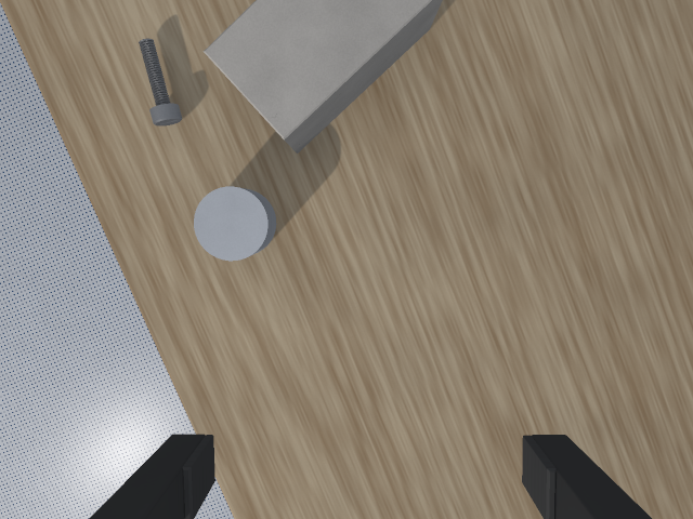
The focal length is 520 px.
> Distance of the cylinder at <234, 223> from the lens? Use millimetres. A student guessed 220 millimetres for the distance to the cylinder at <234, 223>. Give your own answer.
259 millimetres
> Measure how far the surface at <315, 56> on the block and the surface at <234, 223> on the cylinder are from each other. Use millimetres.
89 millimetres
